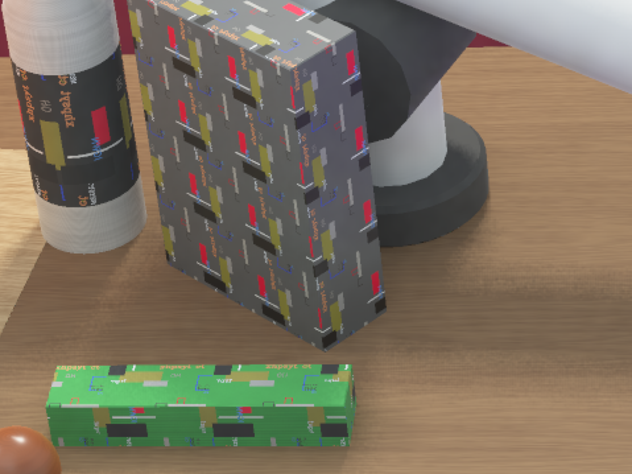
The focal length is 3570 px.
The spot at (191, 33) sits 2.31m from the camera.
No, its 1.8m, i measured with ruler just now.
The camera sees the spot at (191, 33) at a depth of 1.8m.
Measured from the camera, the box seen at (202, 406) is 1.78m away.
